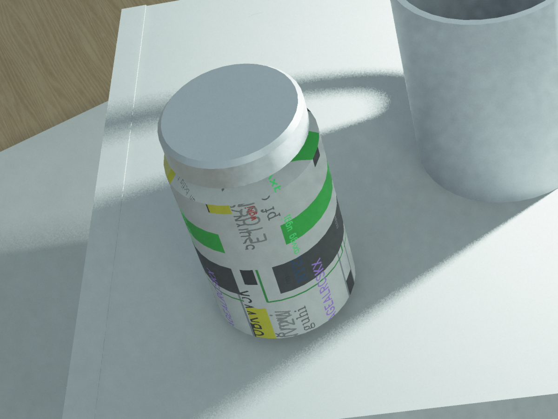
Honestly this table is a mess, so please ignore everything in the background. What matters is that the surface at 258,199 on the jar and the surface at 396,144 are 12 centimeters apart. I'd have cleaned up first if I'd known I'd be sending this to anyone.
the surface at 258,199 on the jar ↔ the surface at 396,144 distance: 12 centimeters
